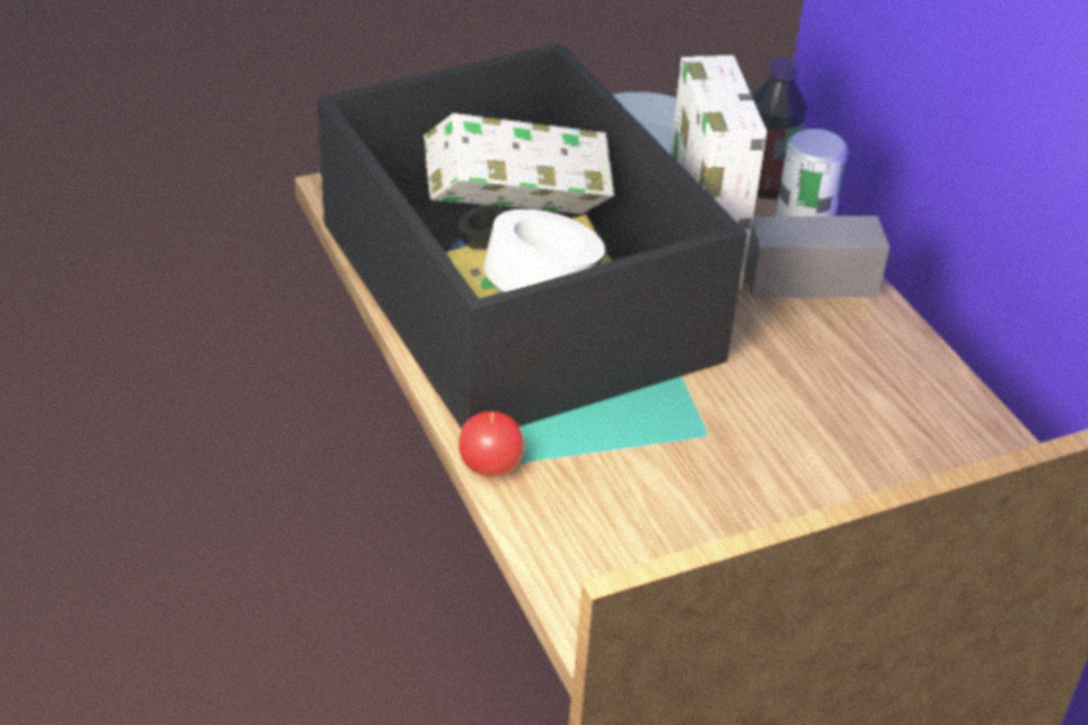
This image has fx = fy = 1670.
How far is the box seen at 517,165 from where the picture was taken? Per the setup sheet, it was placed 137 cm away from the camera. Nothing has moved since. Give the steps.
Depth = 137.0 cm (as stated)
Answer: 137.0 cm
